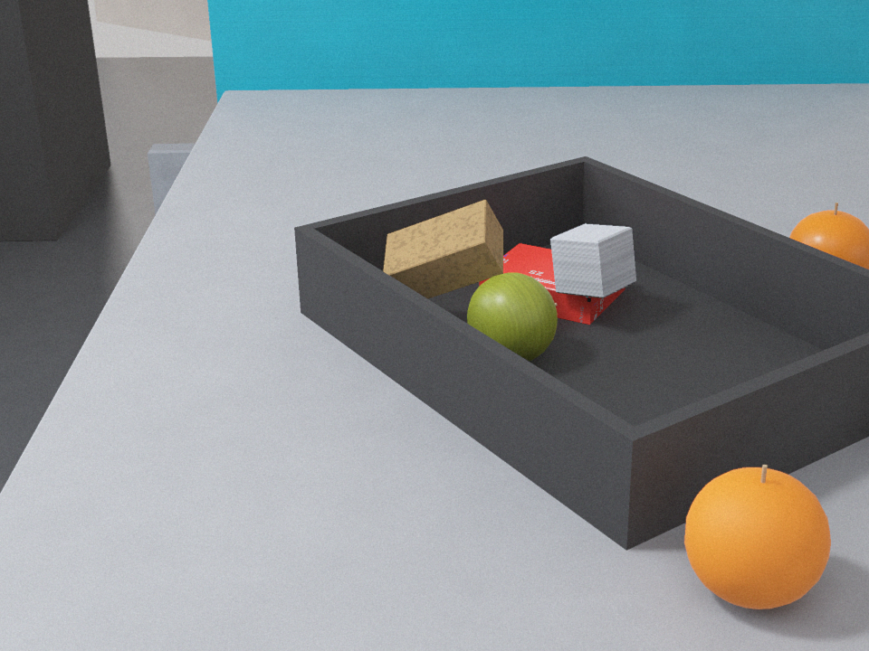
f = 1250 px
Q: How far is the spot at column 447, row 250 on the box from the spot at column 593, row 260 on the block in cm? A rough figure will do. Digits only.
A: 12
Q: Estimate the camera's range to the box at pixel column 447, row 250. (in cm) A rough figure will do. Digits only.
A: 92
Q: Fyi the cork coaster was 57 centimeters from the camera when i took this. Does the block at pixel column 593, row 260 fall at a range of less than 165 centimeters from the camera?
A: Yes.
